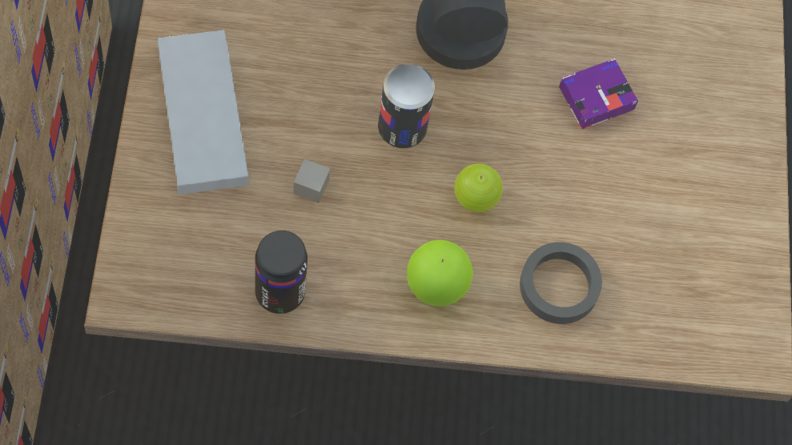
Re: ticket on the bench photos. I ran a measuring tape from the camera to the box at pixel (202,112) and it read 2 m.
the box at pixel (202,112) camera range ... 2 m
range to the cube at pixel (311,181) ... 2 m
